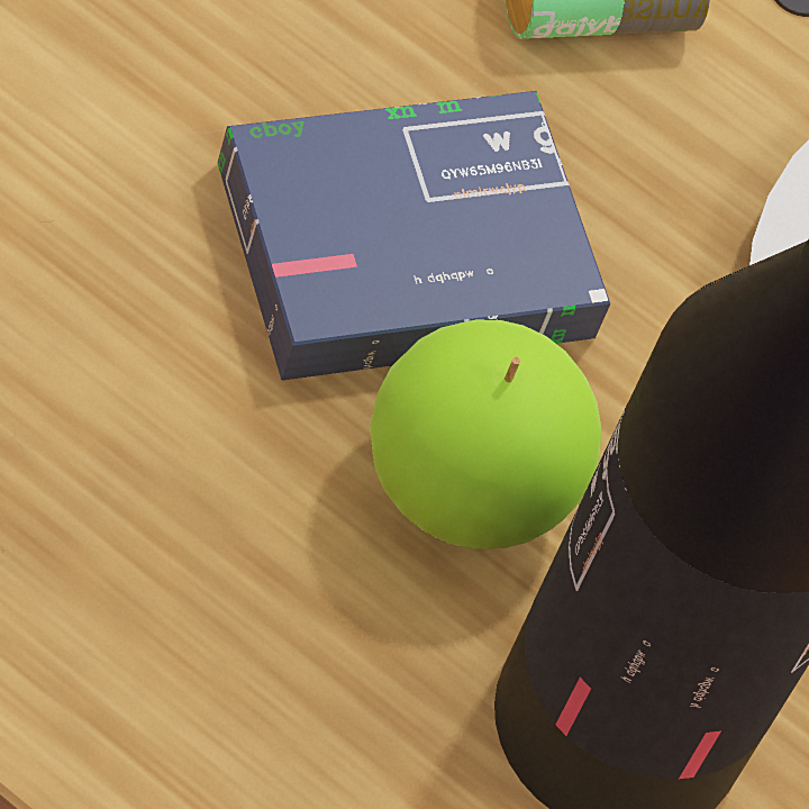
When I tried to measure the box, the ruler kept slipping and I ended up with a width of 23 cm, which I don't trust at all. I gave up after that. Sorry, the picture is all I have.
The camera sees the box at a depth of 114.3 cm.
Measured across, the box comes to 10.6 cm.
